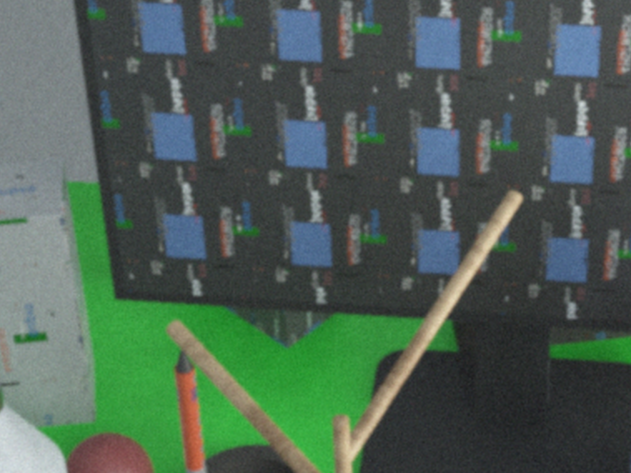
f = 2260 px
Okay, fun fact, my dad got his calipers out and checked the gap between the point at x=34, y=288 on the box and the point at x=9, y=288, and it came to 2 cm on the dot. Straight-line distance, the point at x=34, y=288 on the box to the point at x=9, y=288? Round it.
2 cm
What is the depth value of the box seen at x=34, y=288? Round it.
About 185 cm
